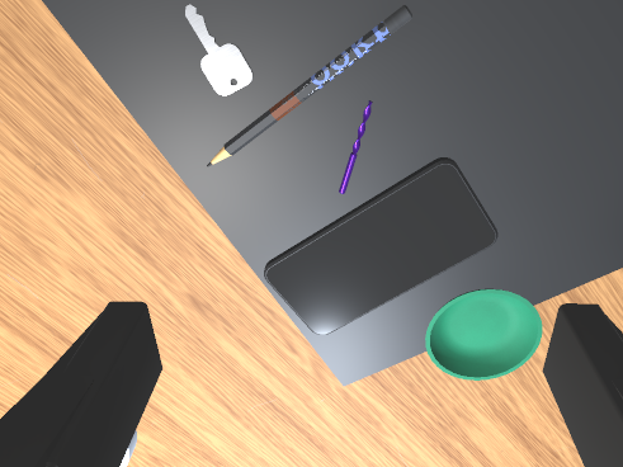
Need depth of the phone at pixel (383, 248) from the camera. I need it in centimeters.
About 31.9 cm
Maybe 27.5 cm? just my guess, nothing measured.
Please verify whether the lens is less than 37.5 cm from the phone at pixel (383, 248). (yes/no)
Yes
